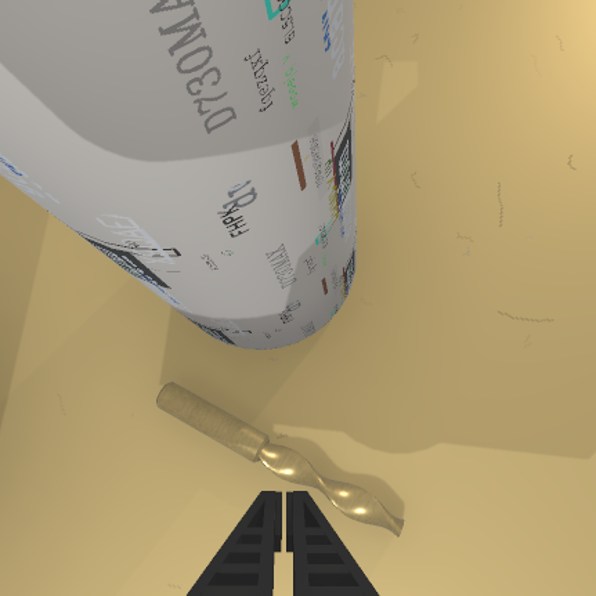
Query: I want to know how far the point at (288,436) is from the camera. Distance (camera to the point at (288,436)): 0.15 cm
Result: About 0.15 meters, going by the photo. Is 0.15 cm a typo?
